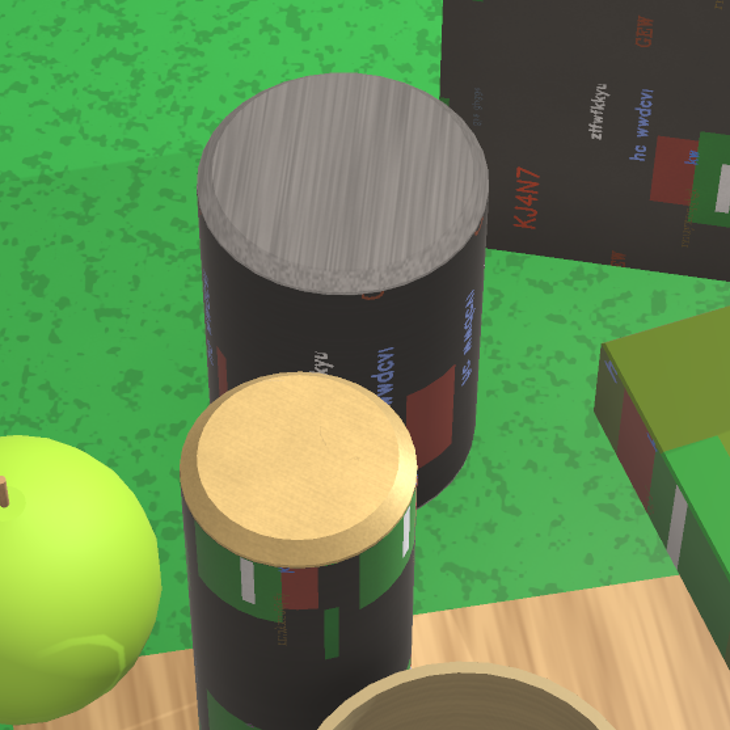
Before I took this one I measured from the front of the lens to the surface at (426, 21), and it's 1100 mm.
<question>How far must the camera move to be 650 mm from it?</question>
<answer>450 mm</answer>
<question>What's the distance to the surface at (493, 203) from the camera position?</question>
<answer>~1010 mm</answer>
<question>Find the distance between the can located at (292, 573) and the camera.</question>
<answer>~761 mm</answer>
